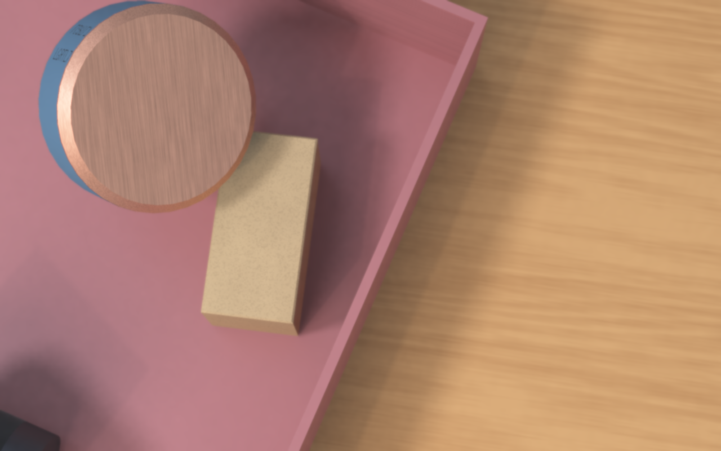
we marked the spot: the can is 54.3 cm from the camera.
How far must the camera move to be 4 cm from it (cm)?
50.3 cm
